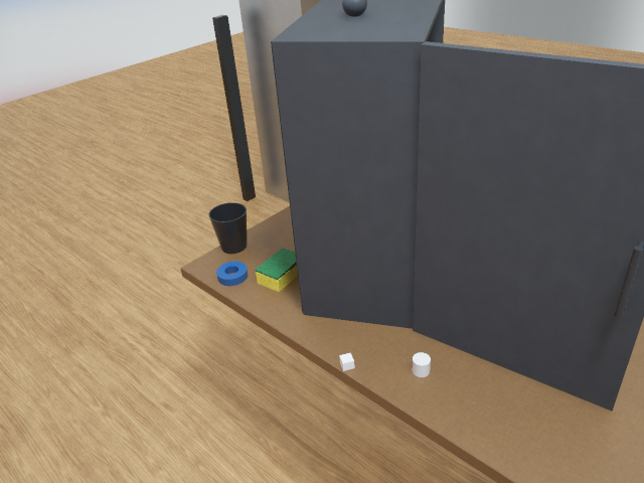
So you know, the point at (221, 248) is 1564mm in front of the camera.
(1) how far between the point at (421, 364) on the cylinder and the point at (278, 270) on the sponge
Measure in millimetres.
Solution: 452mm
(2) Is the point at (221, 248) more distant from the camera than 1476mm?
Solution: yep
